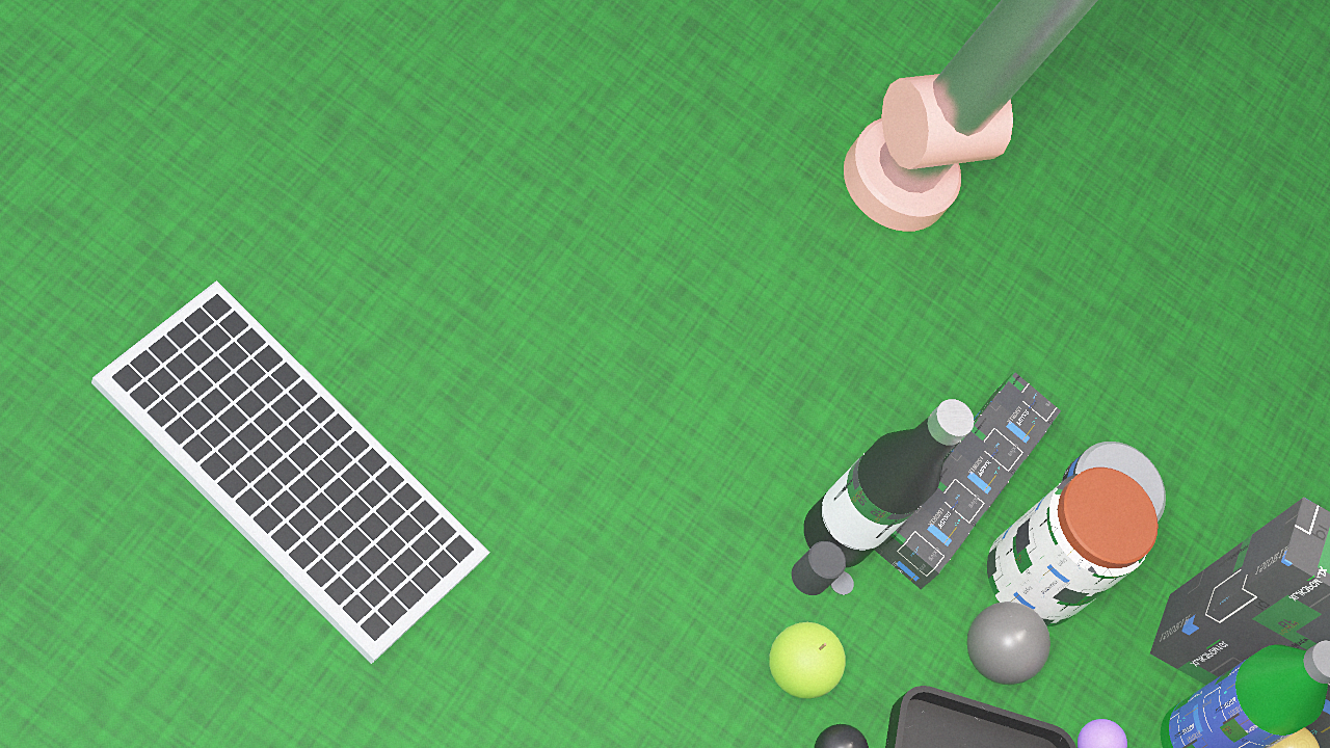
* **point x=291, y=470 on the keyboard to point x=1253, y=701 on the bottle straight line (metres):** 0.8
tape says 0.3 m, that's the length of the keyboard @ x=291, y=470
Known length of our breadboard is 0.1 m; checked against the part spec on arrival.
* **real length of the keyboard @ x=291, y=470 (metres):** 0.3
